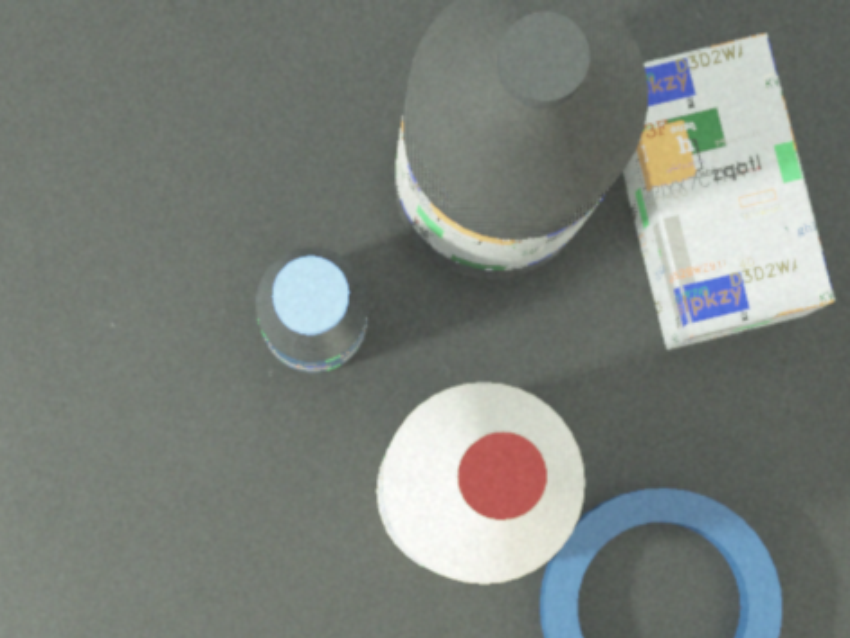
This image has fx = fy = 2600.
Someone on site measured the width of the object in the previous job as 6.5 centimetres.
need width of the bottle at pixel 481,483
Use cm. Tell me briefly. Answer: It's about 7.4 centimetres across.
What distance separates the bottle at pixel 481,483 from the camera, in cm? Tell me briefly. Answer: About 87.1 centimetres from the camera.
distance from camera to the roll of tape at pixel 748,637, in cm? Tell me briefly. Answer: It's roughly 114.6 centimetres from the lens.
